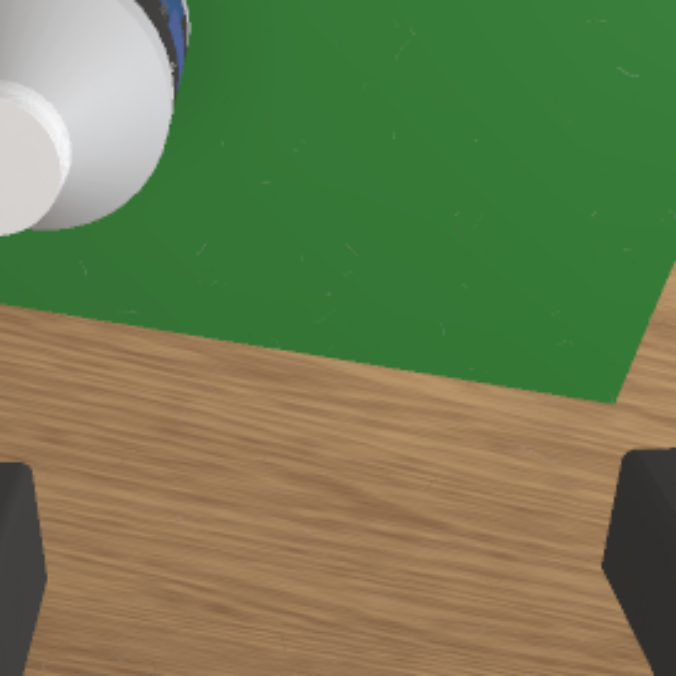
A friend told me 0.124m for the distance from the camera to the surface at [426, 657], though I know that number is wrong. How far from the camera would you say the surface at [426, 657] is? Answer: 0.483m.
